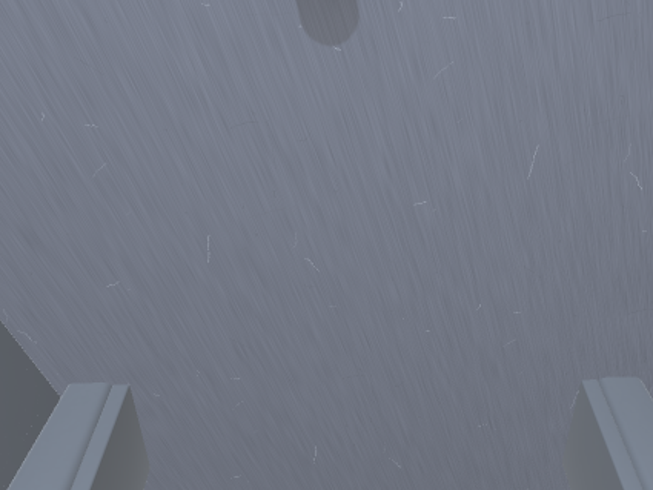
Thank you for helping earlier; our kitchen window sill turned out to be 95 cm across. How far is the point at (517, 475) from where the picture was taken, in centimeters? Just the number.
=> 52
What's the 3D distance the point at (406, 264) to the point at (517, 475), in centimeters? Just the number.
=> 21
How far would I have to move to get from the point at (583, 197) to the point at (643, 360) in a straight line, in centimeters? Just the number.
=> 14
